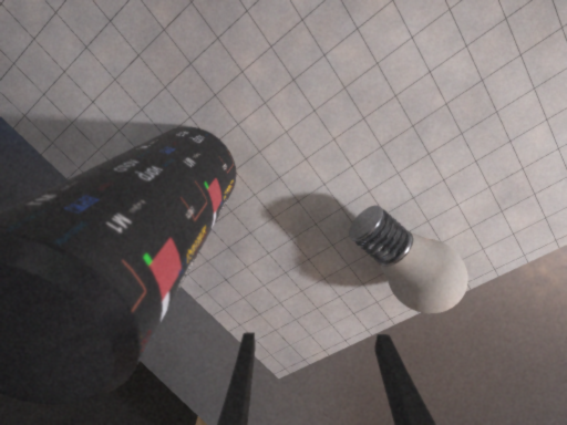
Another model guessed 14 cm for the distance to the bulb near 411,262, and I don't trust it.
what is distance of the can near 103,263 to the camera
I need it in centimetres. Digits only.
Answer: 7.1
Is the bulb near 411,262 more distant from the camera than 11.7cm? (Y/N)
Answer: Y
